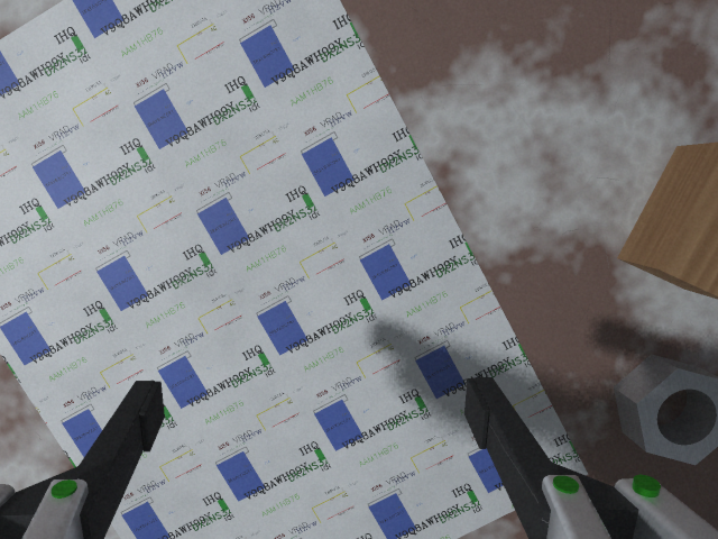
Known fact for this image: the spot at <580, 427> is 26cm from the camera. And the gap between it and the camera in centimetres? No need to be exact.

It's 26cm, as stated.

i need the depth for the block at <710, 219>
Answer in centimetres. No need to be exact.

It's 22cm away.

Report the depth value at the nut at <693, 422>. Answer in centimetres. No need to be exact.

That's 25cm.

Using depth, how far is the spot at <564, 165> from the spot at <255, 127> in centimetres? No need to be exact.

I get 13cm.

